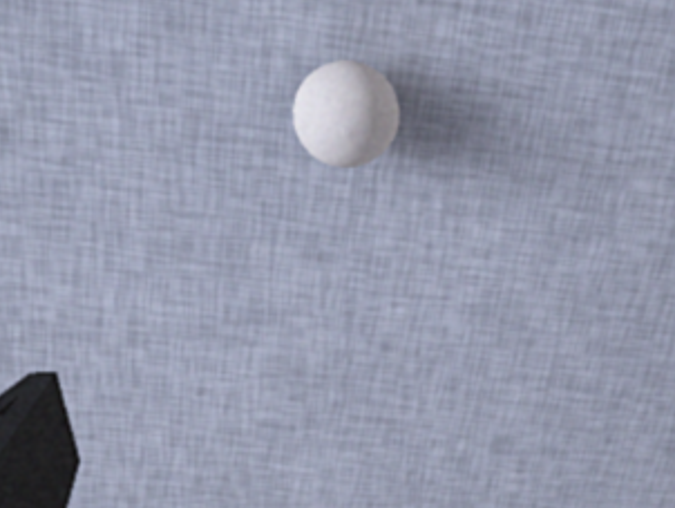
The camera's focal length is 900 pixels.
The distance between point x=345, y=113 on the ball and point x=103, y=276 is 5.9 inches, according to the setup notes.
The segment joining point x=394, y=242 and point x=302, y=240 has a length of 1.7 inches.
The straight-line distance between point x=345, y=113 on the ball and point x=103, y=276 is 5.9 inches.
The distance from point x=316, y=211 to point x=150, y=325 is 3.9 inches.
